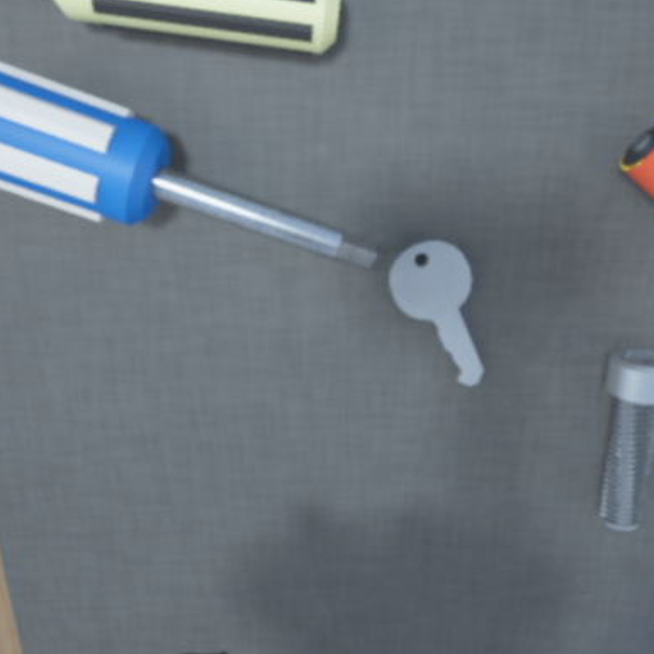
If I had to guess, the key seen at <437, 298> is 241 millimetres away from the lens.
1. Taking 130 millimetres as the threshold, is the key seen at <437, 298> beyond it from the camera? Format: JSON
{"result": true}
